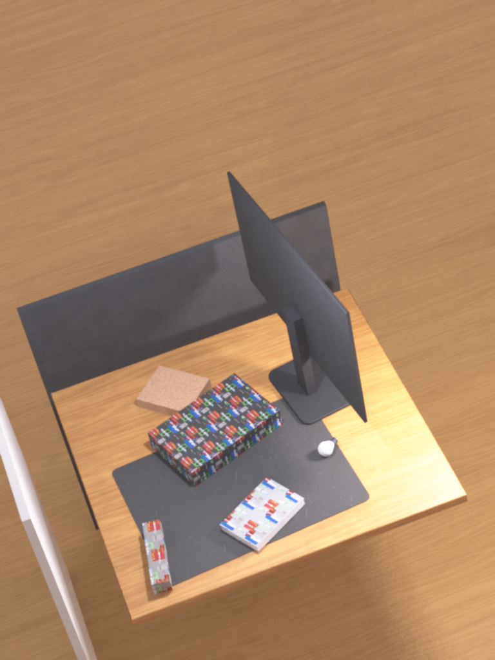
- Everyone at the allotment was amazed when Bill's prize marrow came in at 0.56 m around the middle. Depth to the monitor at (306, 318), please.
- 4.17 m
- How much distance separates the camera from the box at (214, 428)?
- 4.29 m
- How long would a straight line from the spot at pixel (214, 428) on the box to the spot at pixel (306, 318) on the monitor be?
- 0.37 m
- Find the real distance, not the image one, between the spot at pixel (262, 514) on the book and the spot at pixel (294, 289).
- 0.54 m
